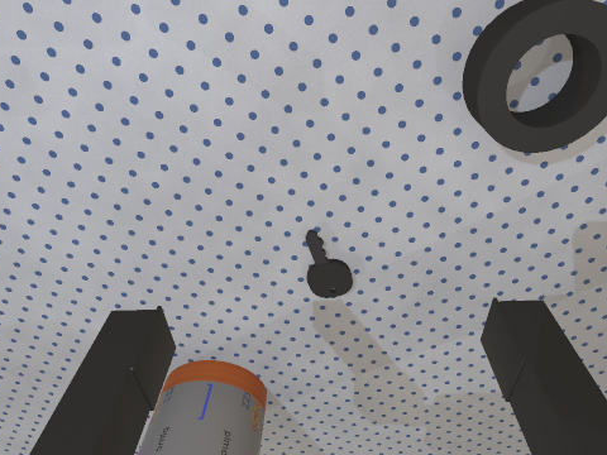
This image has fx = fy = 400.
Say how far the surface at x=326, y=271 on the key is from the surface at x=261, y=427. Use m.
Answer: 0.117 meters
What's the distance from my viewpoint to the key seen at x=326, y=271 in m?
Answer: 0.207 meters
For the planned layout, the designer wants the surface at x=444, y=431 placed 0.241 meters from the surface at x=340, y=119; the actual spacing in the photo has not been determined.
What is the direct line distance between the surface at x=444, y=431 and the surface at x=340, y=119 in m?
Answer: 0.252 meters
